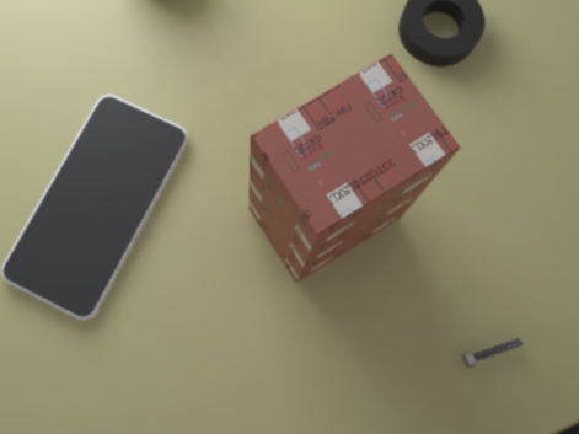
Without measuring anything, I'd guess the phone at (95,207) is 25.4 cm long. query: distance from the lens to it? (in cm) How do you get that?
Actual size ≈ 15.7 cm
Edges: (43, 301), (145, 110)
Size in pixels = √((145 − 43)² + (301 − 110)²) = 217 px
Focal length ≈ 770 px
Depth = focal length × actual size / size in pixels = 770 × 15.7 / 217 = 55.7 cm
